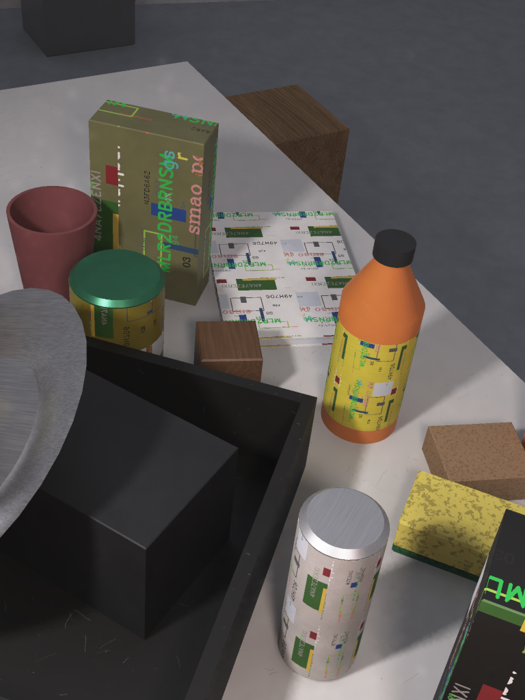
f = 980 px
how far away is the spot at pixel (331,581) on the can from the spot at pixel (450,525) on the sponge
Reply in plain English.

As the crow flies, the spot at pixel (450,525) on the sponge to the spot at pixel (331,581) on the can is 165 millimeters.

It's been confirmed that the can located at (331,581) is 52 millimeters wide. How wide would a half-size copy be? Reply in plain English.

That would be 26 millimeters.

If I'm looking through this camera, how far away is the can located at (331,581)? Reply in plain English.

The can located at (331,581) is at a depth of 563 millimeters.

